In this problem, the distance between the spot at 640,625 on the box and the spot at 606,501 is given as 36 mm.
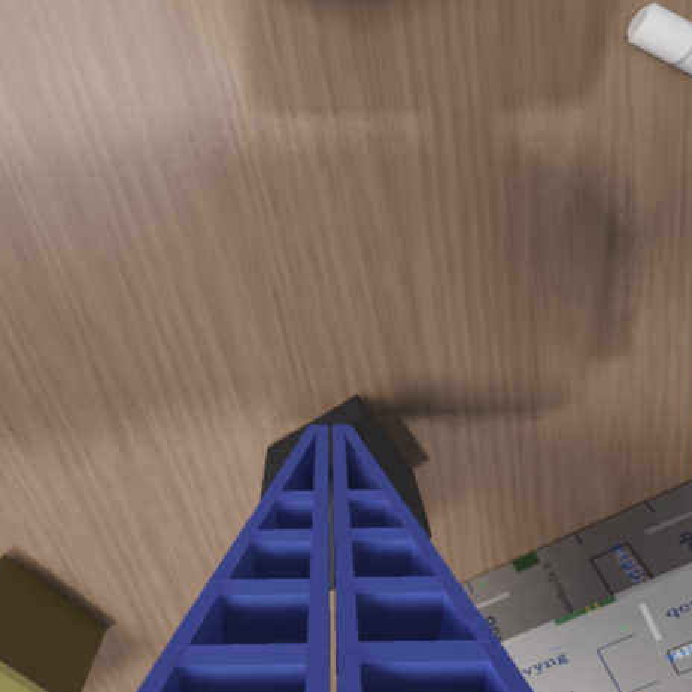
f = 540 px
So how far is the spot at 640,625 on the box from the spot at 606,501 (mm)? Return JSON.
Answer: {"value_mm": 36}
